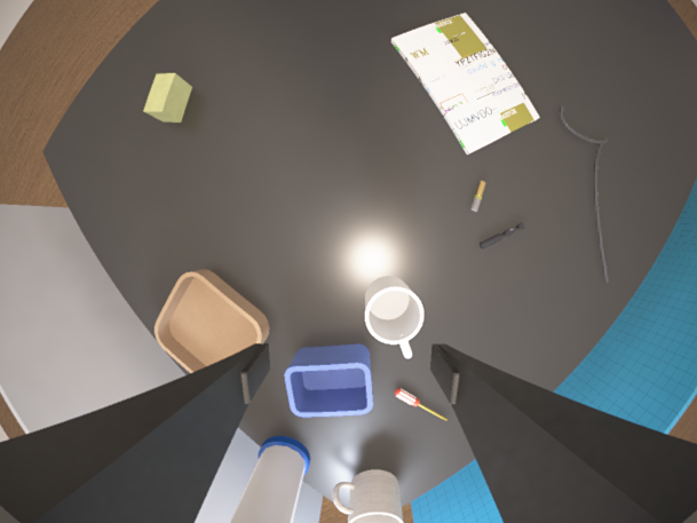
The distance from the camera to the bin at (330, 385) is 45.3 cm.
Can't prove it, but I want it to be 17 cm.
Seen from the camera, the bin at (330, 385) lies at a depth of 45.3 cm.
